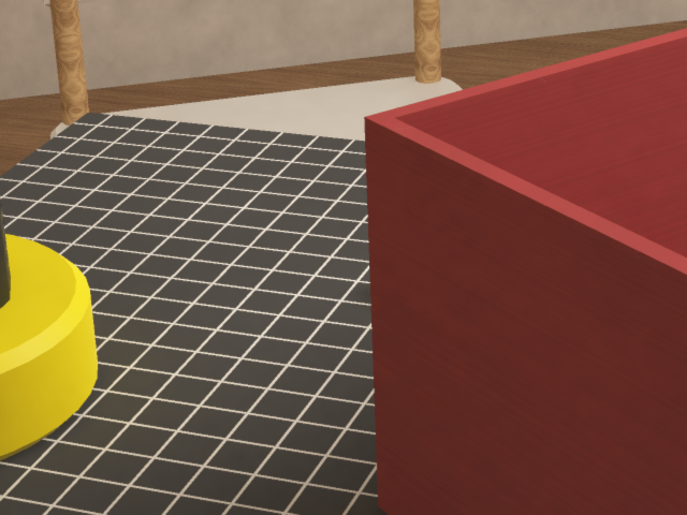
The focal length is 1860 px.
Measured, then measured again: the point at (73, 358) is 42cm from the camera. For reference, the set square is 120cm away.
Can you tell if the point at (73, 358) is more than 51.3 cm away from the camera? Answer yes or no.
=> No
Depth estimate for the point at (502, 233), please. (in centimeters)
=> 32.4 cm
